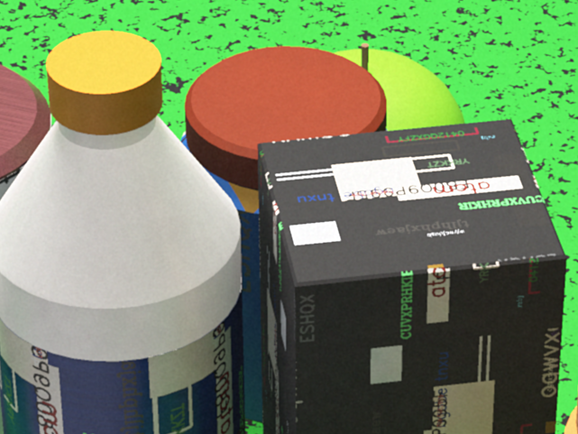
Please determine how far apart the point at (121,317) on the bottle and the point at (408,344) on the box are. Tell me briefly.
3.1 inches

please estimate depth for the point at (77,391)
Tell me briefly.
Somewhere near 29 inches.

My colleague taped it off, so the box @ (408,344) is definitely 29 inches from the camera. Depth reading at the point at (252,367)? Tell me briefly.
Depth: 33.6 inches.

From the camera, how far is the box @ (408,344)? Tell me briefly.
That's 29 inches.

